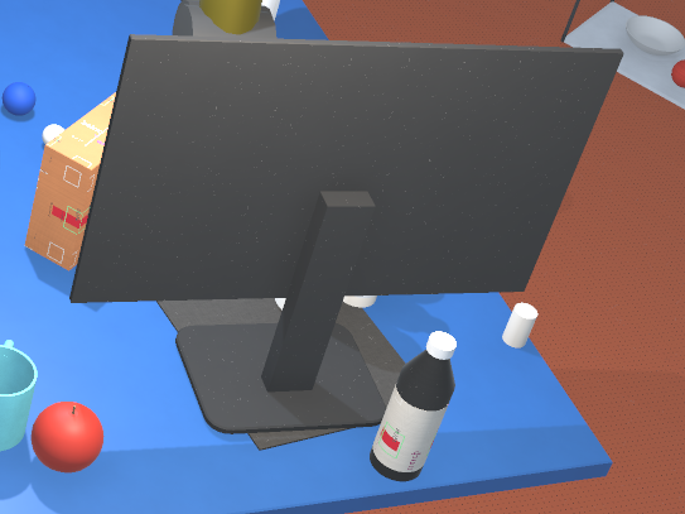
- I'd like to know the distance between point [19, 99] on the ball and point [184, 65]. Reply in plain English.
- It's about 0.64 m.
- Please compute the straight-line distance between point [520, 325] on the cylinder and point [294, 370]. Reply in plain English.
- My estimate is 0.33 m.
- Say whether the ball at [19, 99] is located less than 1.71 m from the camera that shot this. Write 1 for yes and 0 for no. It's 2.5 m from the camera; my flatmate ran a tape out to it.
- 0
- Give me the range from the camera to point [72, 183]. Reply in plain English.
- It's 2.25 m away.
